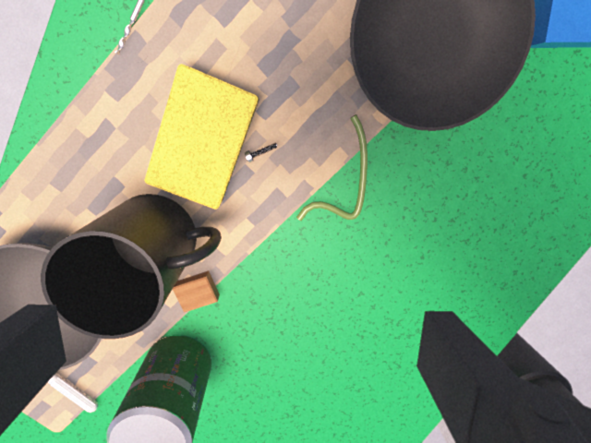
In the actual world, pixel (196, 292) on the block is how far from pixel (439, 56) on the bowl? About 32.4 centimeters
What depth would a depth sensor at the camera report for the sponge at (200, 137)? About 31.3 centimeters
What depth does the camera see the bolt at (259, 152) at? About 34 centimeters
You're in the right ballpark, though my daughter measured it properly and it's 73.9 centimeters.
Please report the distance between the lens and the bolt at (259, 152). 73.9 centimeters
